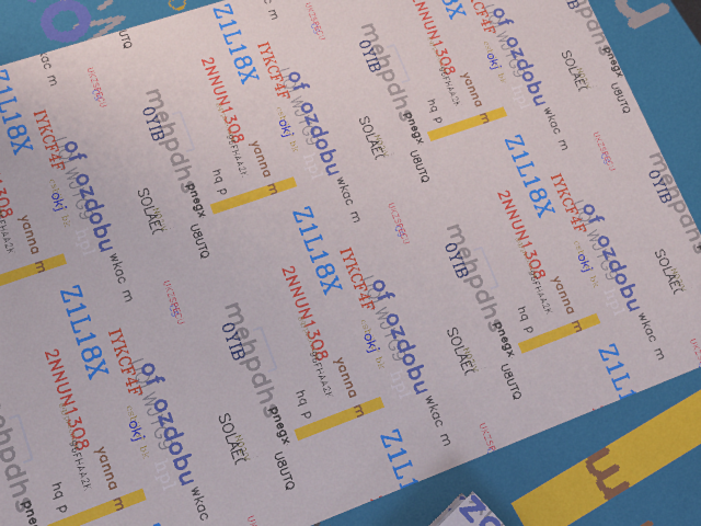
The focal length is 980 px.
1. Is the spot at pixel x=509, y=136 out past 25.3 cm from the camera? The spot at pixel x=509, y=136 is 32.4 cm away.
Yes
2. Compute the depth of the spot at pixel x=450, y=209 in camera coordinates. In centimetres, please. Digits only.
31.5
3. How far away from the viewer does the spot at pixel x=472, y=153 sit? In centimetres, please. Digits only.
32.1
